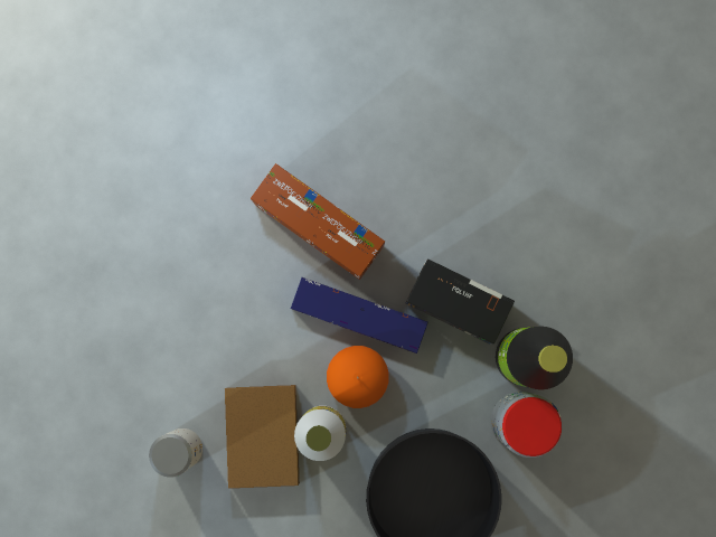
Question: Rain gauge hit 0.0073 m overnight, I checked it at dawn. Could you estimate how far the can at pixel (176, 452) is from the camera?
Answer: About 1.83 m.

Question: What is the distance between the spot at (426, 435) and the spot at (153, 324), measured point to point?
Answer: About 0.39 m.

